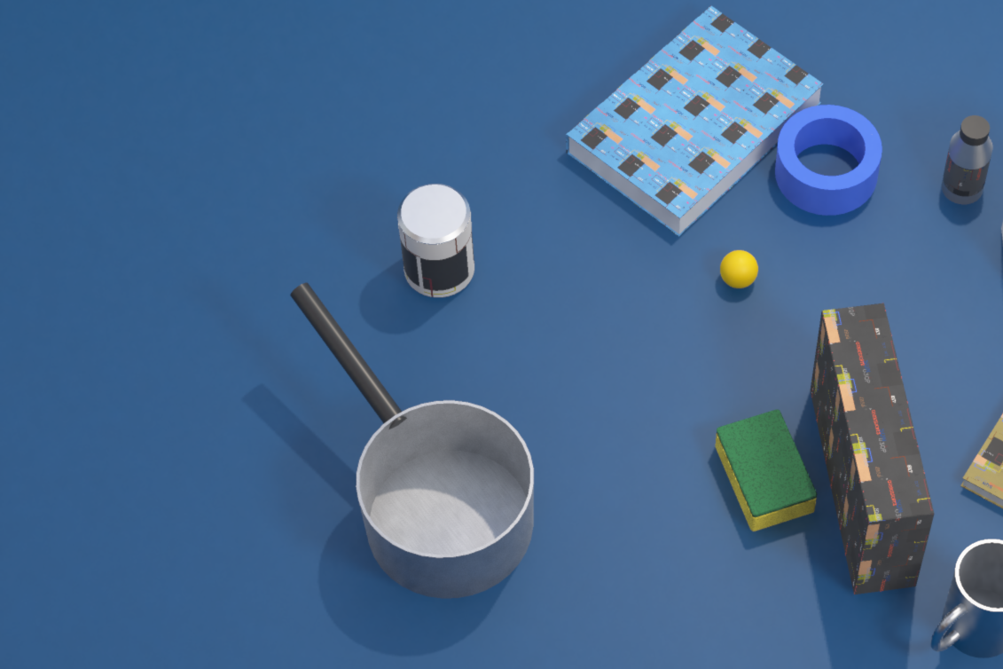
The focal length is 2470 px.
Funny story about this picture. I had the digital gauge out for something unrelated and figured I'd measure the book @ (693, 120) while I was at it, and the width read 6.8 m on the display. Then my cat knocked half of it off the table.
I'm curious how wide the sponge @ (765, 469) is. 0.07 m
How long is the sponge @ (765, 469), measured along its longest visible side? 0.11 m
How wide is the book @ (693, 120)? That 6.8 m doesn't fit this picture. I'd estimate 0.17 m.
